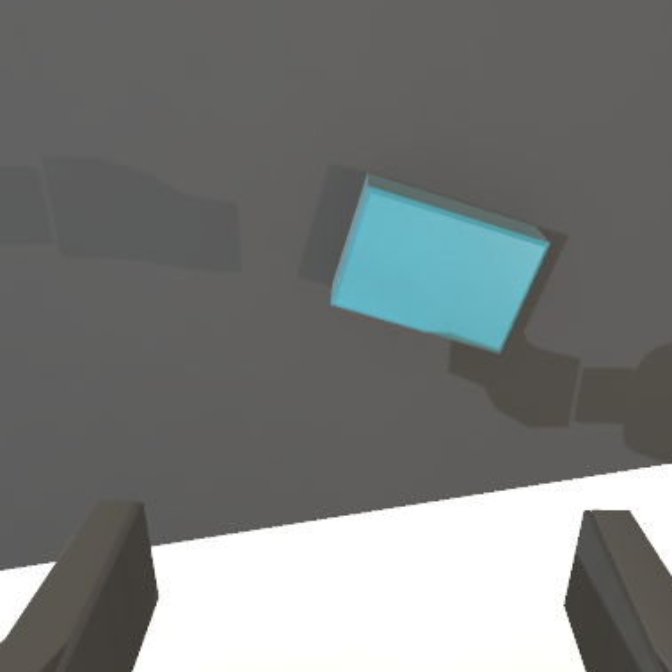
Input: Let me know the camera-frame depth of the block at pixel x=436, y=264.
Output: Around 206 millimeters
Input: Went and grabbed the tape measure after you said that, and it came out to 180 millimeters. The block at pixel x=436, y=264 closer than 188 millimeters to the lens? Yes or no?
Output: Yes
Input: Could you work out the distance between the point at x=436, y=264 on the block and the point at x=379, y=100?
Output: Around 48 millimeters
